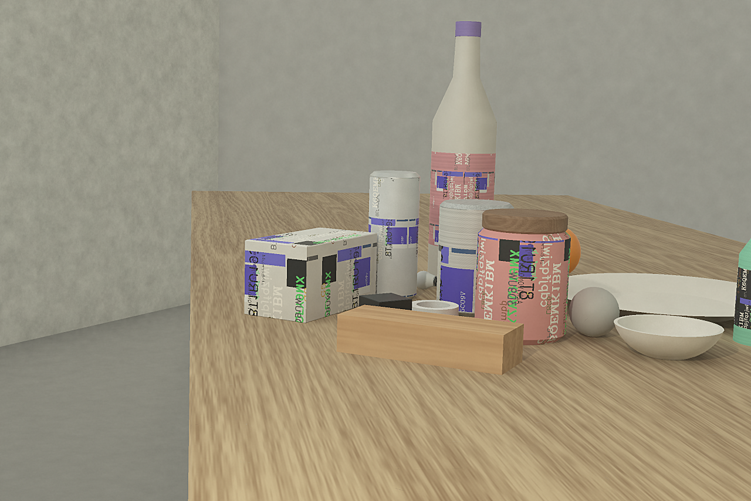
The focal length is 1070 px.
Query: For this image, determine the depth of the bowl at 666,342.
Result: About 873 mm.
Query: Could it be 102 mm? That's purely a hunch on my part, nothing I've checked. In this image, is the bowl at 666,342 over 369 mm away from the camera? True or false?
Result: True.
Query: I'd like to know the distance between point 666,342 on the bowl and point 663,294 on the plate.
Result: About 321 mm.
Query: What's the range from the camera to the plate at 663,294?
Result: About 1183 mm.
